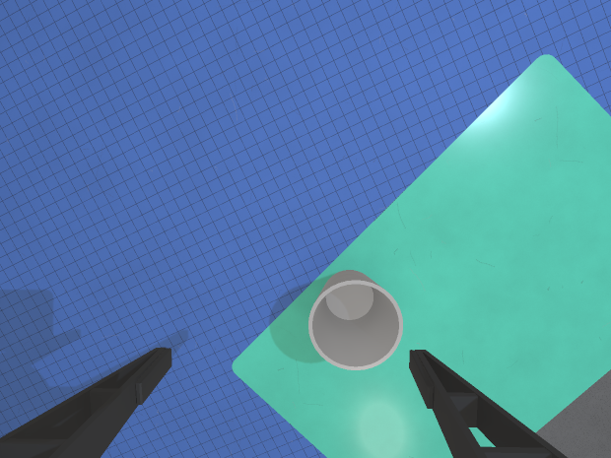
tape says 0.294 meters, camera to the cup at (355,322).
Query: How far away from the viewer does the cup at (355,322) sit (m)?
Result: 0.294 meters
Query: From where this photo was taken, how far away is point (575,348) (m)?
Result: 0.298 meters
